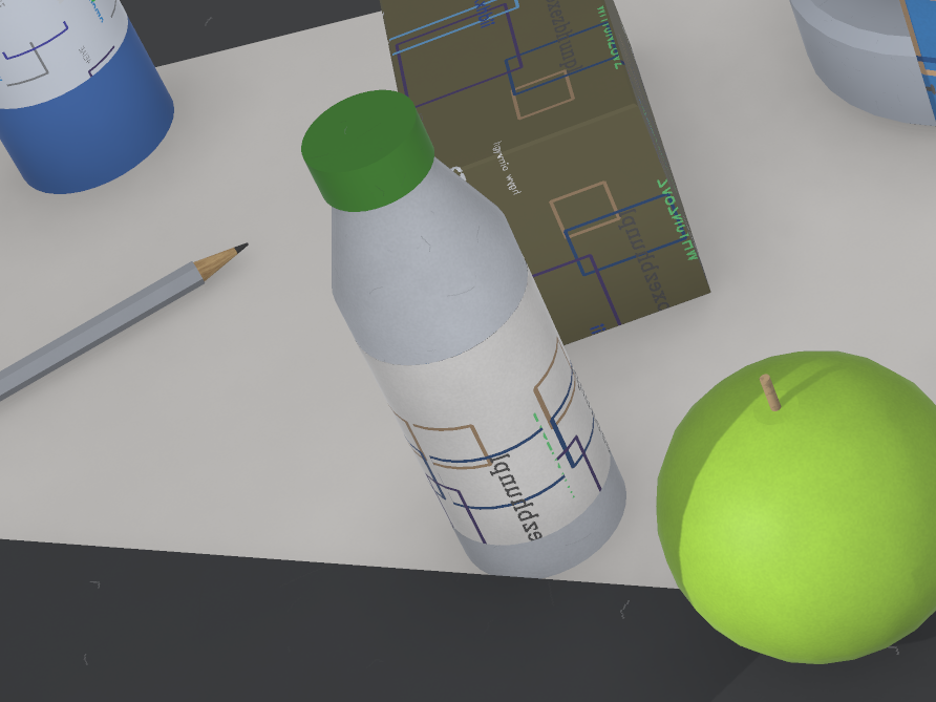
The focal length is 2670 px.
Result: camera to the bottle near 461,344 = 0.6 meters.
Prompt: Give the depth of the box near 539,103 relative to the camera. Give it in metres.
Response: around 0.675 meters

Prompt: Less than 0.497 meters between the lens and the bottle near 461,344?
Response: no

